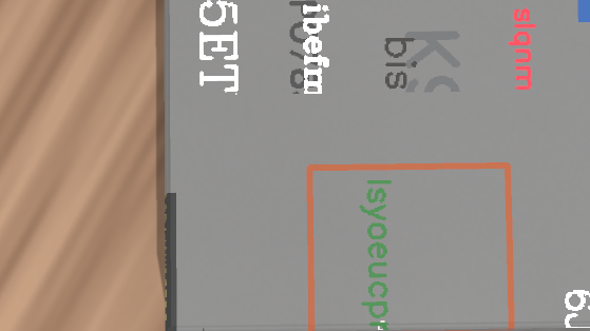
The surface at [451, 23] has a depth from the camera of 0.39m.
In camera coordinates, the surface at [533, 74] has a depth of 0.389m.
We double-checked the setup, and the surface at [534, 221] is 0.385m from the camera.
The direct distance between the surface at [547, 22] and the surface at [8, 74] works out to 0.08m.
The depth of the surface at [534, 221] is 0.385m.
